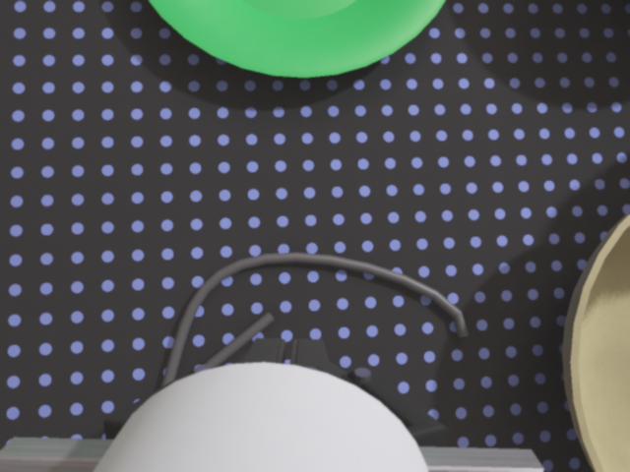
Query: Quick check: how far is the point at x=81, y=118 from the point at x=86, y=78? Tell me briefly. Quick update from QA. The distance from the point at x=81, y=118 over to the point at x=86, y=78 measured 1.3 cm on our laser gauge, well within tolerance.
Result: It comes to 1.3 cm.
